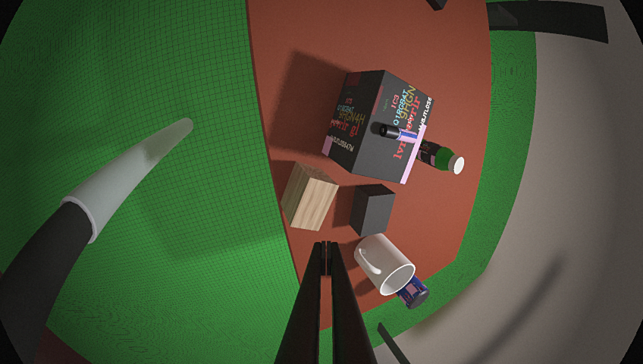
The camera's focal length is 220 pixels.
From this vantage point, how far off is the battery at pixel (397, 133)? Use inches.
9
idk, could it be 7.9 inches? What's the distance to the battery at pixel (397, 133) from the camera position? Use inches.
9
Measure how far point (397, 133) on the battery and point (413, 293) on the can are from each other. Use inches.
15
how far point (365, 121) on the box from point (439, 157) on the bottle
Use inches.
7.1
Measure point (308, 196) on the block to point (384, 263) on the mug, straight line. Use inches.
8.2
